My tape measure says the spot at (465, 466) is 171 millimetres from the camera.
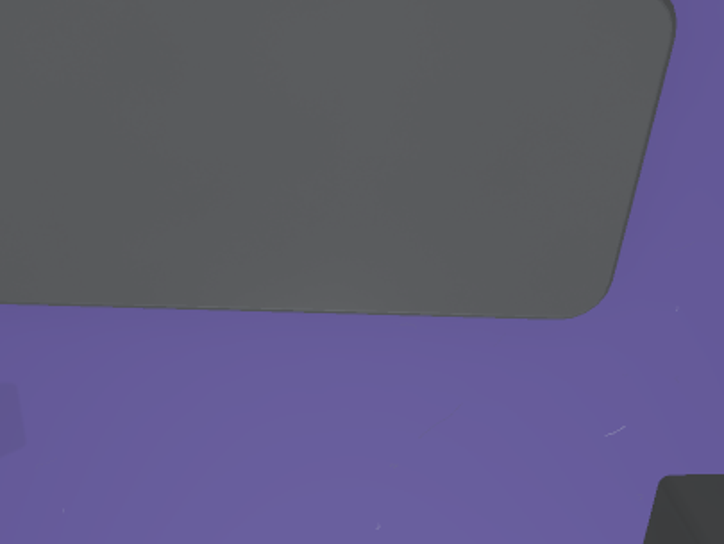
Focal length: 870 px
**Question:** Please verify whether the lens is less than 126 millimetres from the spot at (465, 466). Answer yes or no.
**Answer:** no

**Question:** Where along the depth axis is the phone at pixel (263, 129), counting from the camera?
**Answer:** 129 millimetres

